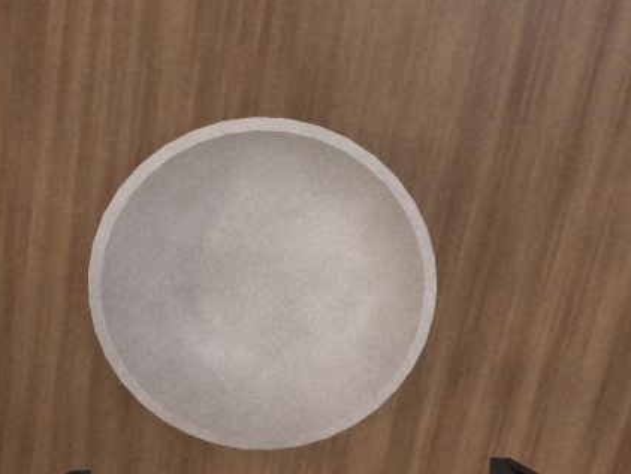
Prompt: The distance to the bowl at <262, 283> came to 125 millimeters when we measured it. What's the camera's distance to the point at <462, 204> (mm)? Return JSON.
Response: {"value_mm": 127}

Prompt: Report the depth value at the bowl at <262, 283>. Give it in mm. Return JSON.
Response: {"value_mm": 125}

